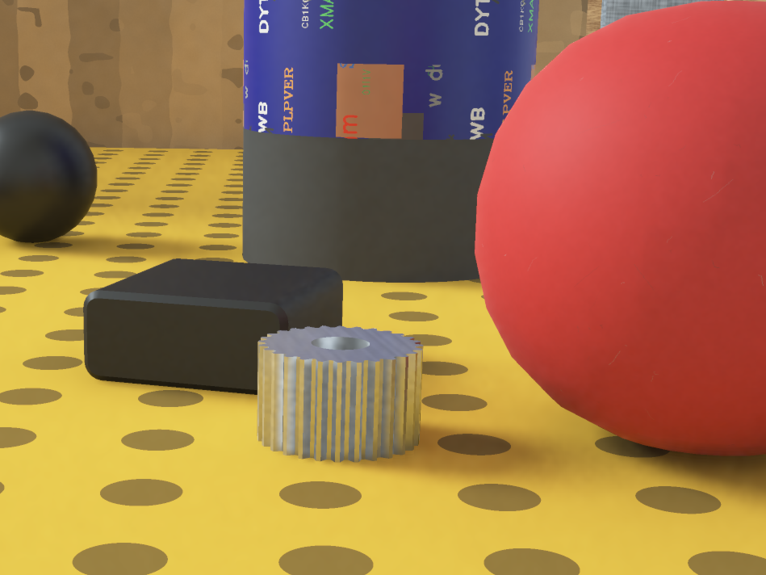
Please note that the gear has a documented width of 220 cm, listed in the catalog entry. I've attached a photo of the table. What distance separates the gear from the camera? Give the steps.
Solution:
220 cm can't be right, so I'll go by the picture.
True size ≈ 2.7 cm
Edge pixels: (258, 393), (421, 395)
Size in the image = √((421 − 258)² + (395 − 393)²) = 163 px
Focal length ≈ 1330 px
Depth = focal length × true size ÷ size in the image = 1330 × 2.7 ÷ 163 = 22.0 cm
